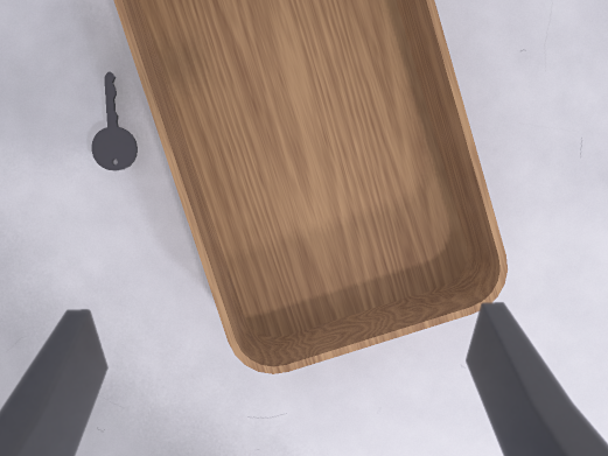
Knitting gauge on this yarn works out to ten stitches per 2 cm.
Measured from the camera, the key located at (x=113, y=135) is 30 cm away.
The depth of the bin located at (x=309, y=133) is 31 cm.
